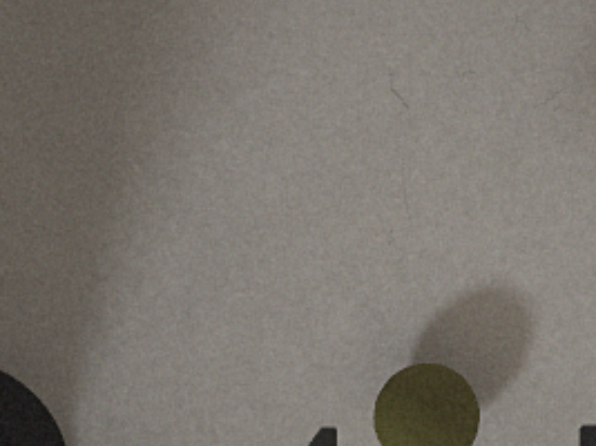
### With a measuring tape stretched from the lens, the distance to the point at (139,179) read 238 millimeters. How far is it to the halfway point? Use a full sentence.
It works out to 119 millimeters.

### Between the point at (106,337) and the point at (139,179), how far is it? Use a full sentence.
The Euclidean distance from the point at (139,179) to the point at (106,337) measures 66 millimeters.

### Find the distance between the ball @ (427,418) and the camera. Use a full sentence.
The camera sees the ball @ (427,418) at a depth of 167 millimeters.

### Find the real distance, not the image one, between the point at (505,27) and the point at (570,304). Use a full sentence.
Going straight from the point at (505,27) to the point at (570,304) covers 92 millimeters.

